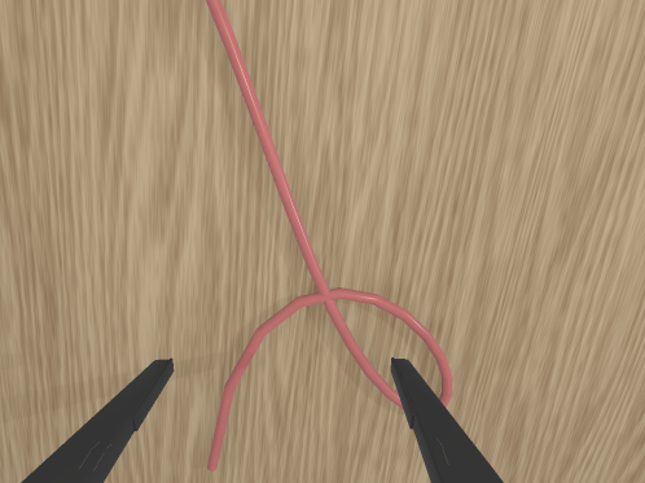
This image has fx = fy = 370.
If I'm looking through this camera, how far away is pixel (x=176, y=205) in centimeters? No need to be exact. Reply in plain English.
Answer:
The depth of pixel (x=176, y=205) is 14 cm.
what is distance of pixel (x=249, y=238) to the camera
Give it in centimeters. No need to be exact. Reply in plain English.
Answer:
The camera sees pixel (x=249, y=238) at a depth of 14 cm.
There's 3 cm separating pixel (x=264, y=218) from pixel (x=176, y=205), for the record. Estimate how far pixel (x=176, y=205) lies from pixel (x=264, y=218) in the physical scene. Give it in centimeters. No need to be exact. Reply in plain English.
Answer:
As the crow flies, pixel (x=264, y=218) to pixel (x=176, y=205) is 3 cm.
